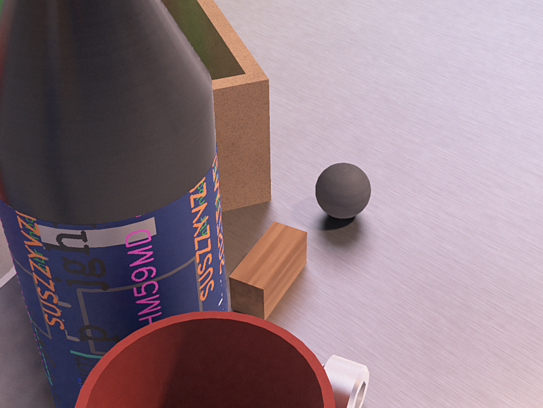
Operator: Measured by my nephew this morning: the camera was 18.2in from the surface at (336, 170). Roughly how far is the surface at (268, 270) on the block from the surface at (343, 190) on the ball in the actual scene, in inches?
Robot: ~3in
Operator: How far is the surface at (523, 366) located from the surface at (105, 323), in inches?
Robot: ~8.6in
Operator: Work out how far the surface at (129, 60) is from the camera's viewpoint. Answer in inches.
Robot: ~9in
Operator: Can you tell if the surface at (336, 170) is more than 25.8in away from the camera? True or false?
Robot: false
